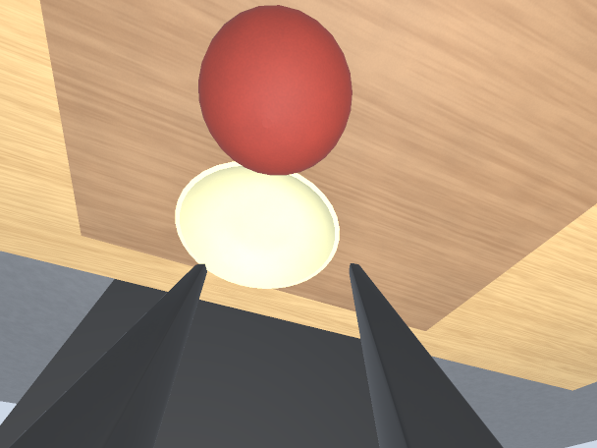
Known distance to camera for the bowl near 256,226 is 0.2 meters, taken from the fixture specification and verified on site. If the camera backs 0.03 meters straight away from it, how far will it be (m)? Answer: 0.23 meters
